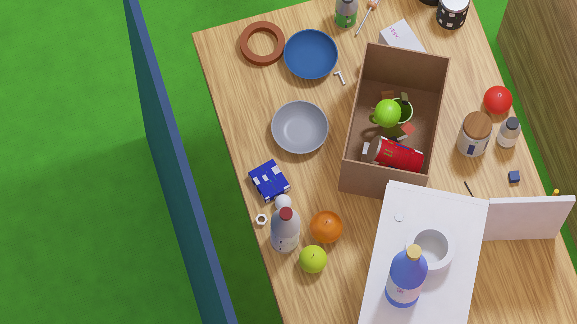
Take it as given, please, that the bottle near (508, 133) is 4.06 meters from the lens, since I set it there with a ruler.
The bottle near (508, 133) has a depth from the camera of 4.06 meters.
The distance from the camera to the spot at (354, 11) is 4.16 meters.
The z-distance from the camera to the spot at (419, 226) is 3.73 meters.
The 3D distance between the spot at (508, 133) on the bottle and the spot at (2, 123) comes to 1.53 meters.
